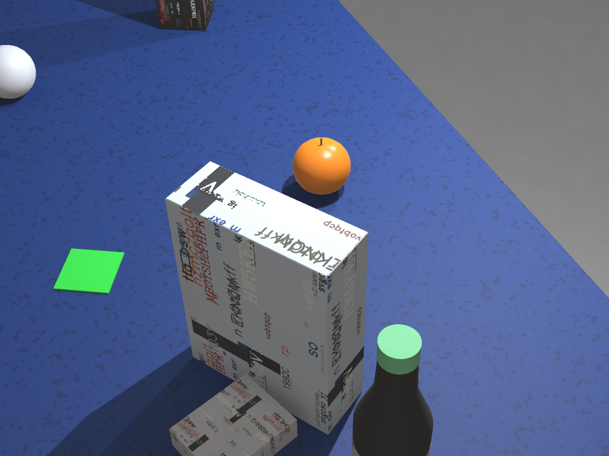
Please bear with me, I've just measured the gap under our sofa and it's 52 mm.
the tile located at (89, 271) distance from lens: 961 mm
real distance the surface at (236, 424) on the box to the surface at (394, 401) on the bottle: 219 mm
